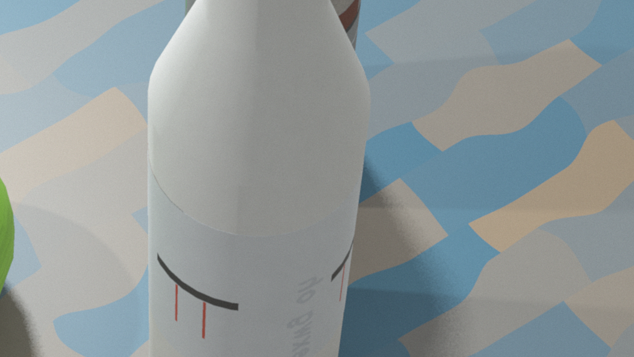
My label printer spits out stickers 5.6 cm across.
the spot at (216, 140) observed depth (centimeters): 56.6
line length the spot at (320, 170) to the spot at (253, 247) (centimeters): 3.4
